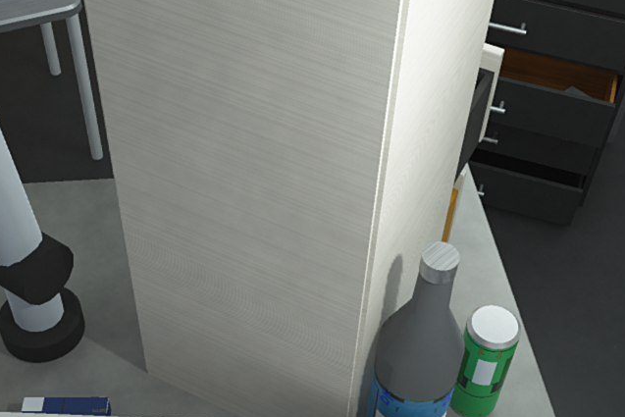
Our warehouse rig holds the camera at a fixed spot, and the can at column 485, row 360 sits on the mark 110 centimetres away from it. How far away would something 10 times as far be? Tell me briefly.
That comes to 1100 centimetres.
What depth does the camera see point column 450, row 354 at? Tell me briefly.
That's 96 centimetres.
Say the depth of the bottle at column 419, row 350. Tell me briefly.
The depth is 95 centimetres.
